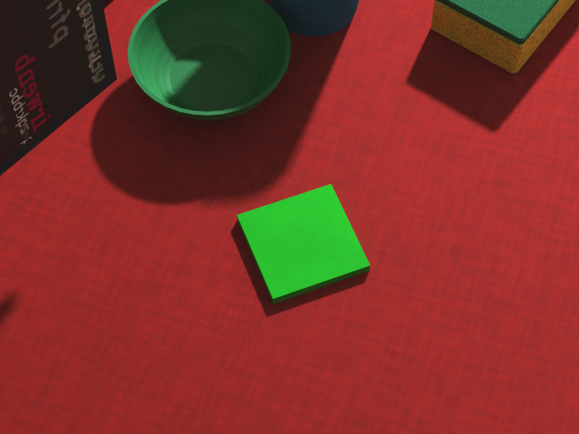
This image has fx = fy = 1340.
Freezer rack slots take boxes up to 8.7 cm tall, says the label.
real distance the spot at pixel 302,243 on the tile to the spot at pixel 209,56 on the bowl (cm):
16.7
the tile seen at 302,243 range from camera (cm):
85.5
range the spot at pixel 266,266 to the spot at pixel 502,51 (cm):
22.9
